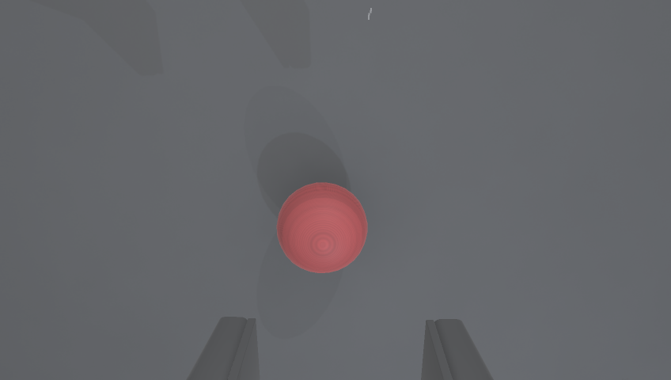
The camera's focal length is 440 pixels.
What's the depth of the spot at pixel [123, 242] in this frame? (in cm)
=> 21.2
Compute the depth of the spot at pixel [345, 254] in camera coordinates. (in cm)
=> 17.9
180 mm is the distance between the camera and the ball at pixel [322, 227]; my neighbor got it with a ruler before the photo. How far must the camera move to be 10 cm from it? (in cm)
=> 8
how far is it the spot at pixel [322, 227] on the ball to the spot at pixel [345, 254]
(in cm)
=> 1.6
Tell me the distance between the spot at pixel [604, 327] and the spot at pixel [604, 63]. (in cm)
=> 14.5
